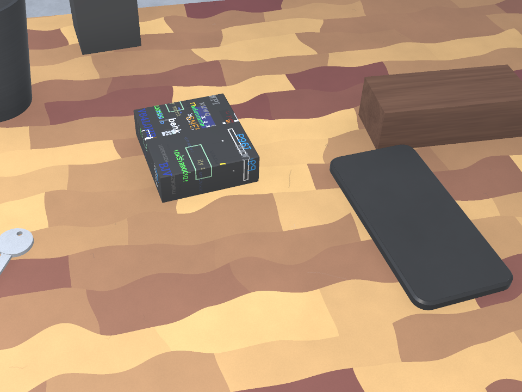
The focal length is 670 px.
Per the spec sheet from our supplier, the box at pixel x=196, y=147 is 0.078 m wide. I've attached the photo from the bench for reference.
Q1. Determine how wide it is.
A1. 0.078 m

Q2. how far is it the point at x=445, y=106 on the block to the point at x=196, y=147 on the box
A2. 0.194 m

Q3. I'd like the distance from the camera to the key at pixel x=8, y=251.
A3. 0.447 m

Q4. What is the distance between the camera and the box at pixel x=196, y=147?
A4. 0.495 m

